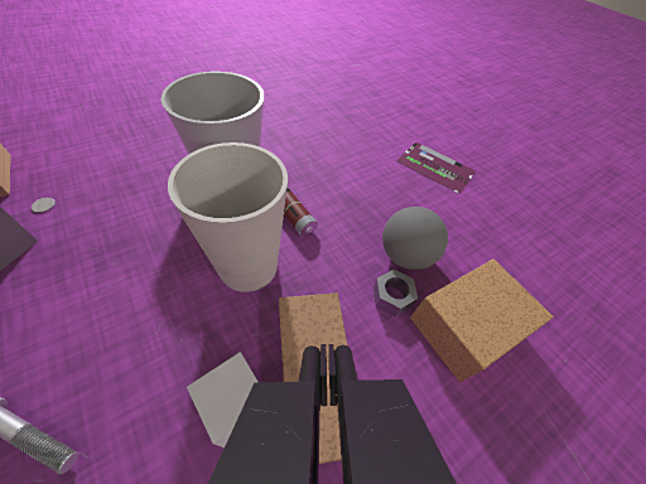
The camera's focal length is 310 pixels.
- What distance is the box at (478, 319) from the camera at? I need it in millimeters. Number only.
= 225
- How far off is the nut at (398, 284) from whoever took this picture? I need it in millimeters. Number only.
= 274
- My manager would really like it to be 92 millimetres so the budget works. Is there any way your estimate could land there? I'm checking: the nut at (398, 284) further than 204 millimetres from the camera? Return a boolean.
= true
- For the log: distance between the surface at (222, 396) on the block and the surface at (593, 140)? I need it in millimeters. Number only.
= 584
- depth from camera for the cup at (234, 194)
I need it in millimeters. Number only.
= 248
